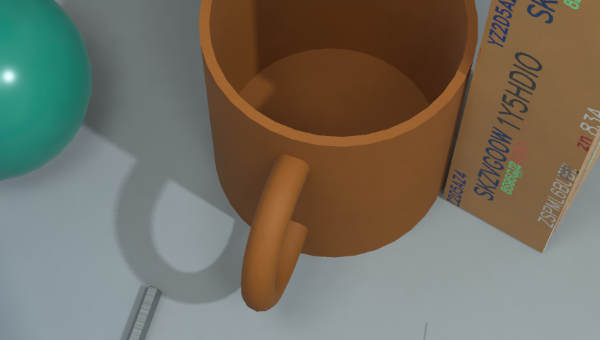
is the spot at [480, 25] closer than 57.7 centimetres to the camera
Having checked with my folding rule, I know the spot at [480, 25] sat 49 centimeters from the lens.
yes

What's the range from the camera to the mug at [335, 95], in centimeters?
Depth: 47.3 centimetres.

